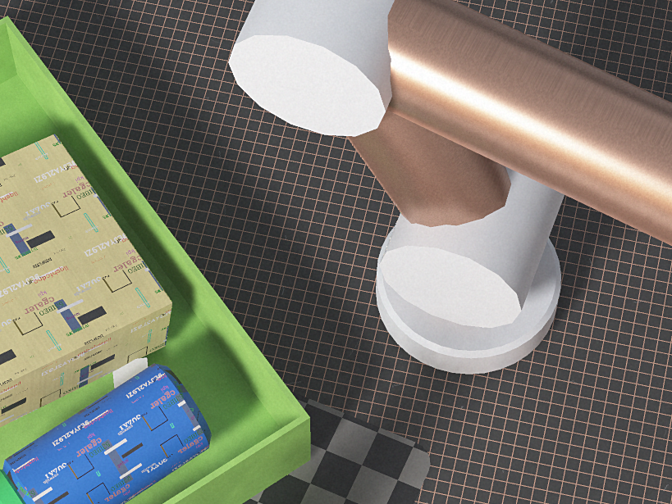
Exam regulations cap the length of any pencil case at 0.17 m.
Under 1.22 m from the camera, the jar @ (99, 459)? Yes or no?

No

